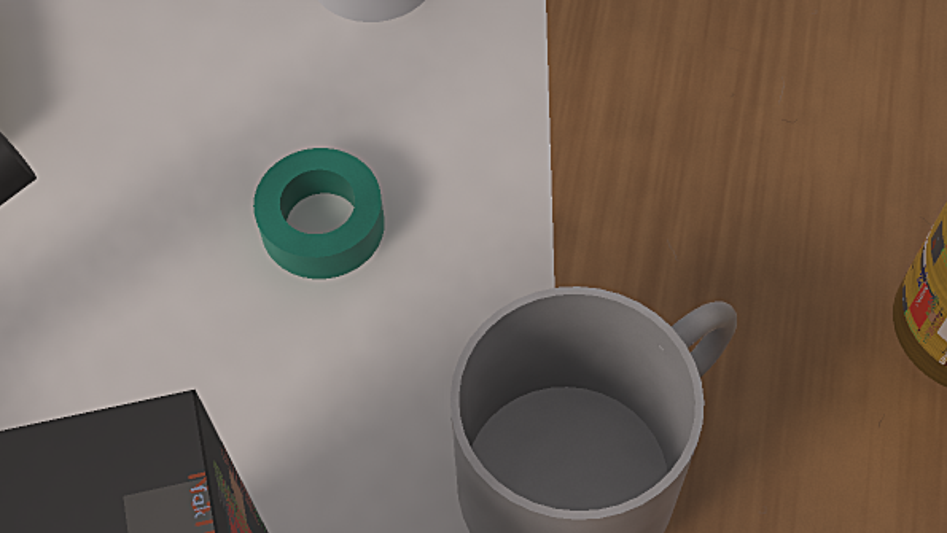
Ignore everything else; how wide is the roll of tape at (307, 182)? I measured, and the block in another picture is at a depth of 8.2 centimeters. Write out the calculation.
Depth ≈ 57.5 cm
Edges: (258, 225), (380, 201)
Size in the image = √((380 - 258)² + (225 - 201)²) = 124 px
Focal length ≈ 1360 px
Actual size = depth × size in the image / focal length = 57.5 × 124 / 1360 = 5.2 cm
